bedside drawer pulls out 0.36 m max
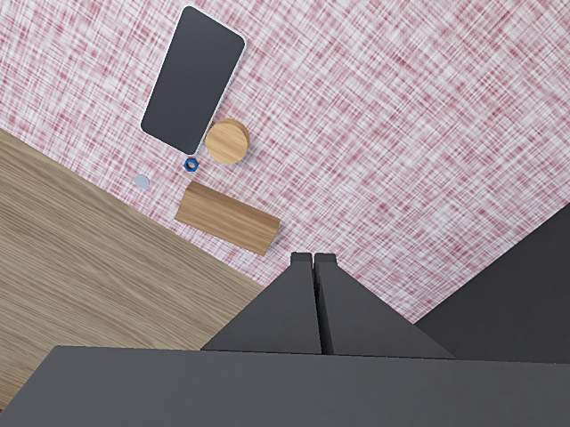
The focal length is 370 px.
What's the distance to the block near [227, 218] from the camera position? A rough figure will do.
About 0.47 m.
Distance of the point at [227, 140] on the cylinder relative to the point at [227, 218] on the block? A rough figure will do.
About 0.1 m.
